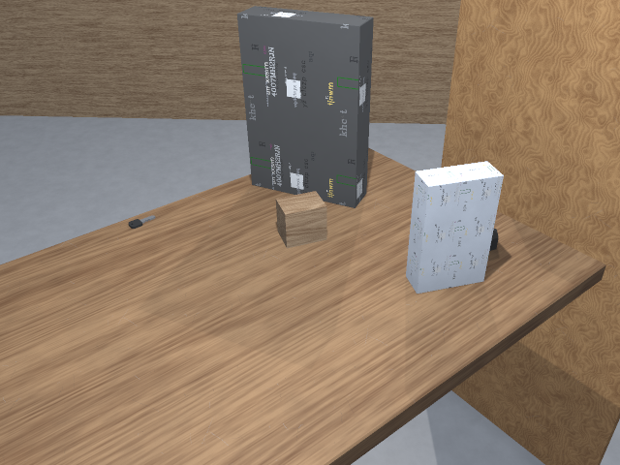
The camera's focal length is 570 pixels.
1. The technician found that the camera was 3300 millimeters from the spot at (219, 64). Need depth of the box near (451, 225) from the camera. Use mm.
That's 713mm.
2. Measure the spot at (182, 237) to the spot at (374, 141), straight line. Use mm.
It comes to 2425mm.
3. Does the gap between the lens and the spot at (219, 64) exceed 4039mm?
Nope
